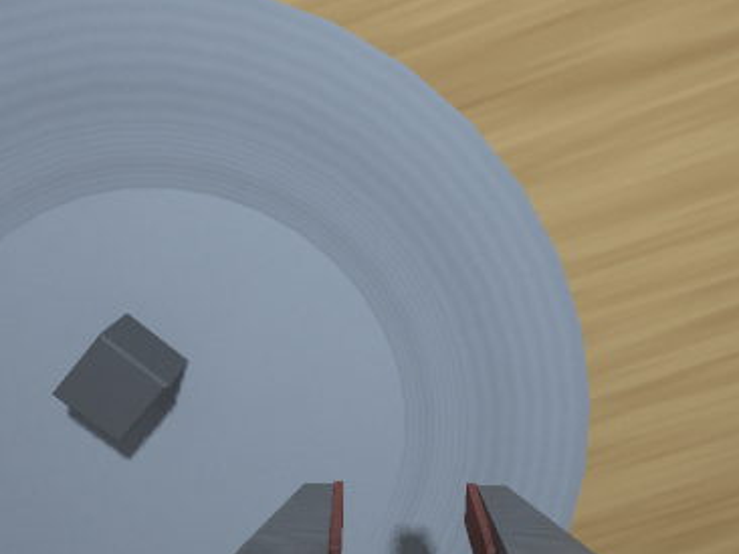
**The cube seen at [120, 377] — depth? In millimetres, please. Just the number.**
183

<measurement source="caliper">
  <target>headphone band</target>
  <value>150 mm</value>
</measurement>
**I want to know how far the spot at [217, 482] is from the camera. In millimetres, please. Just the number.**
215

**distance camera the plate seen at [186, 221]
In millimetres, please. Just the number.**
198

